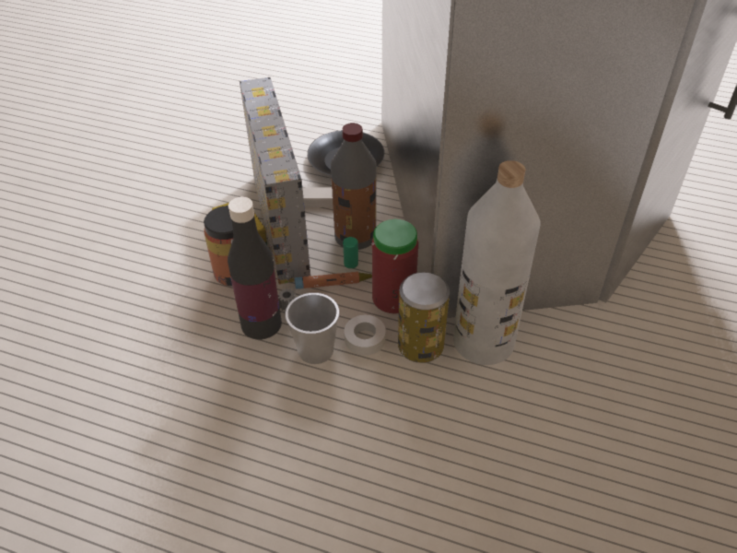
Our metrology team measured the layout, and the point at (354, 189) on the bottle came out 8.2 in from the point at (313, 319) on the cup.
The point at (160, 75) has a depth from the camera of 62.2 in.
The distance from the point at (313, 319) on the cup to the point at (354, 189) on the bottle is 8.2 in.
